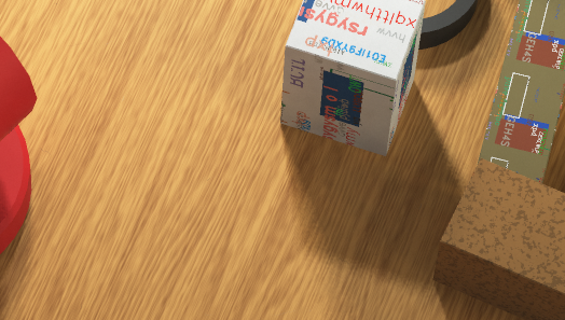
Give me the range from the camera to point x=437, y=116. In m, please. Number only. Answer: 2
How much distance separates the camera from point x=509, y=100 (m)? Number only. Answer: 1.96
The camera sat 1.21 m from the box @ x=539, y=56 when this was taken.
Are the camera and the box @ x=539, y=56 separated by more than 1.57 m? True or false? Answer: false
